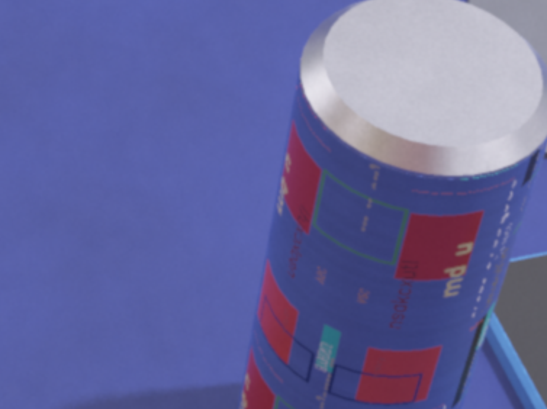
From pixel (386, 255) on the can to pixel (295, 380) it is 5.2 centimeters.
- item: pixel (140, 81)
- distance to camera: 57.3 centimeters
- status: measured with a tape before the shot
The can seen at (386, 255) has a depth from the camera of 39.4 centimeters.
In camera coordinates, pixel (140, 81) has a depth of 57.3 centimeters.
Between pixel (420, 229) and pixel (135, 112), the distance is 19.2 centimeters.
